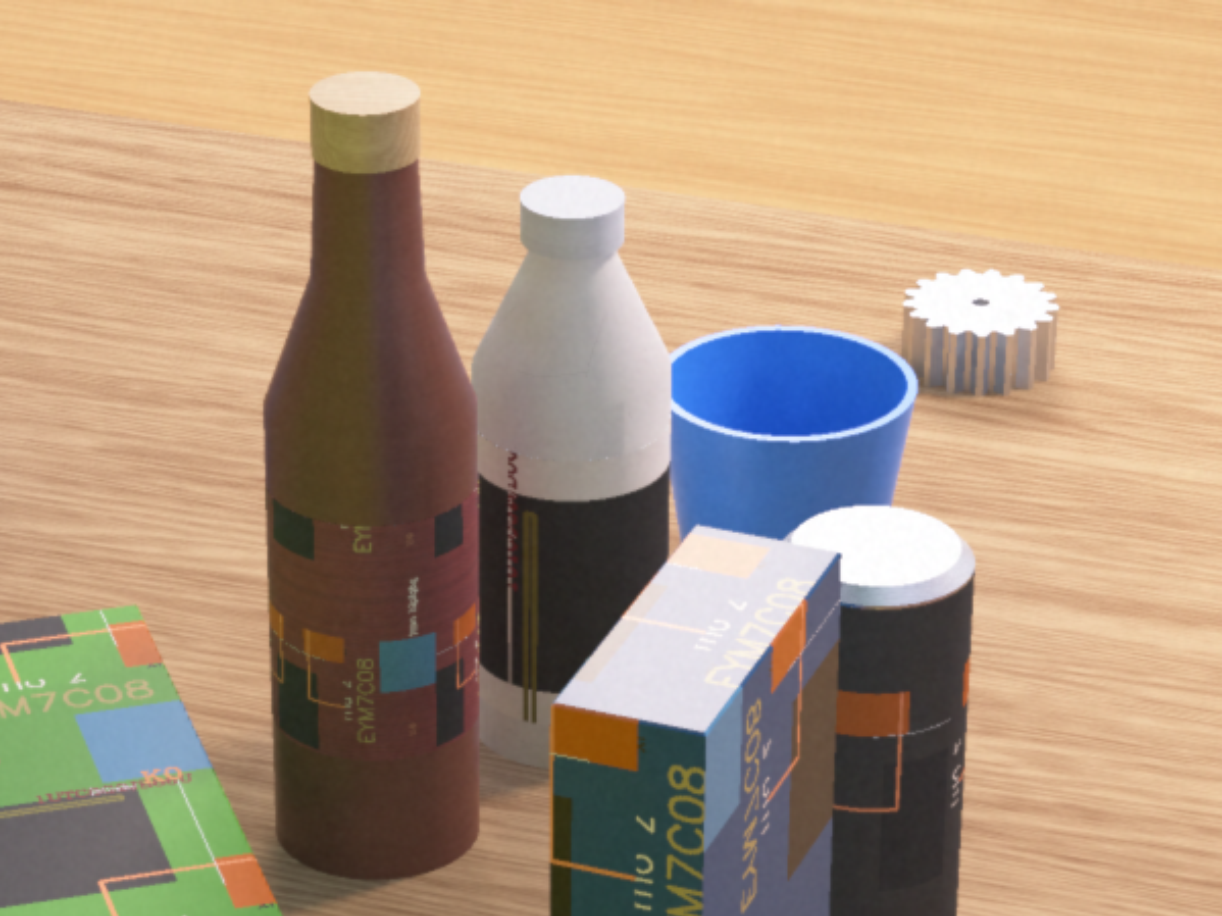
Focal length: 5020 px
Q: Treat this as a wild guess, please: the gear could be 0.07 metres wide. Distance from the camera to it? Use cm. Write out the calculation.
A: Actual size: about 5.3 cm
Opposite edges: (902, 328), (1056, 339)
Size in the image = sqrt((1056 - 902)^2 + (339 - 328)^2) = 154 px
Depth = focal length * actual size / size in the image = 5020 * 5.3 / 154 = 172.8 cm
